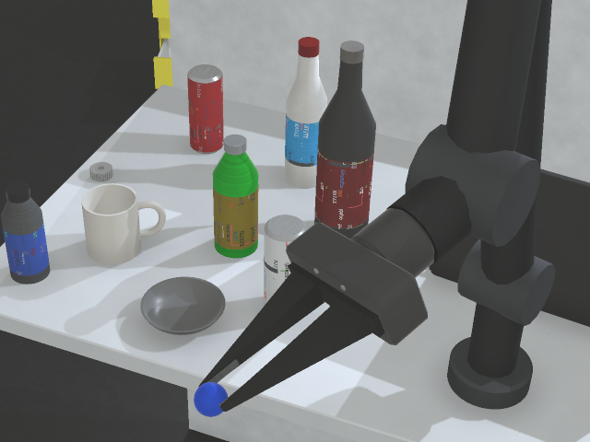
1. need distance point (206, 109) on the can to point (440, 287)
Going straight from point (206, 109) on the can to point (440, 287) covers 0.463 m.
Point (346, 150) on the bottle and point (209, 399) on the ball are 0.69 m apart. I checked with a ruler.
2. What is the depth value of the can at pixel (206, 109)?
In camera coordinates, the can at pixel (206, 109) has a depth of 1.677 m.
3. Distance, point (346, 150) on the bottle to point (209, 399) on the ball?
Measured in 3D, the distance from point (346, 150) on the bottle to point (209, 399) on the ball is 0.69 m.
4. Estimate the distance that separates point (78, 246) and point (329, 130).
Measured in 3D, the distance from point (78, 246) to point (329, 130) is 0.391 m.
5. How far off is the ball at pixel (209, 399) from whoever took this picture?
The camera sees the ball at pixel (209, 399) at a depth of 0.8 m.
